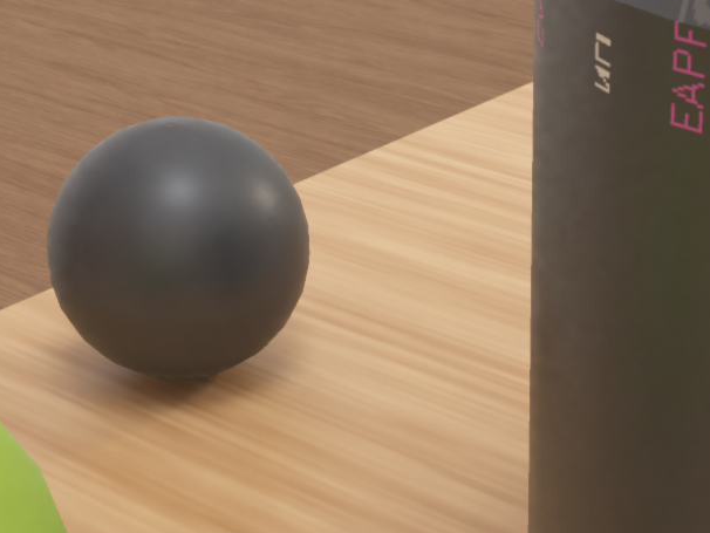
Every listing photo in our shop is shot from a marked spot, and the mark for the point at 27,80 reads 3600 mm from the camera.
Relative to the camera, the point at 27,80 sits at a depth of 3600 mm.
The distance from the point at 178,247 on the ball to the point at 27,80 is 3357 mm.
